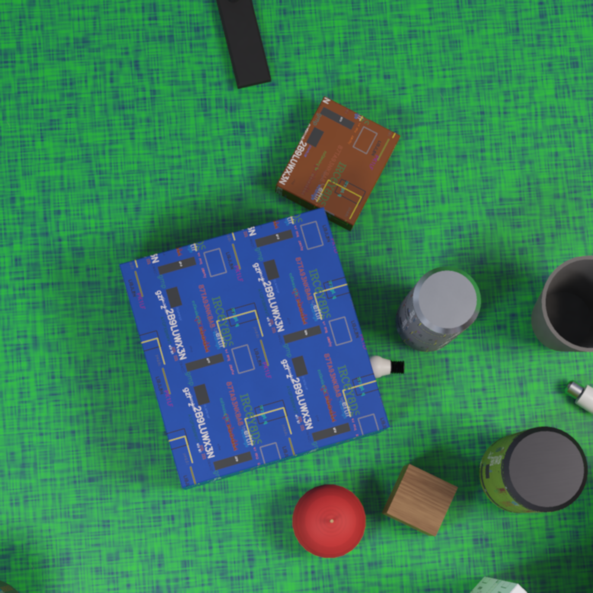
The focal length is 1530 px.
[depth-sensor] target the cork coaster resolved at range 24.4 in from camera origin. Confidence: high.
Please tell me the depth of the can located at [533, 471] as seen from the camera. About 46.1 in
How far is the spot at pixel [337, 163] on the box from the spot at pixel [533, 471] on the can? About 12.4 in
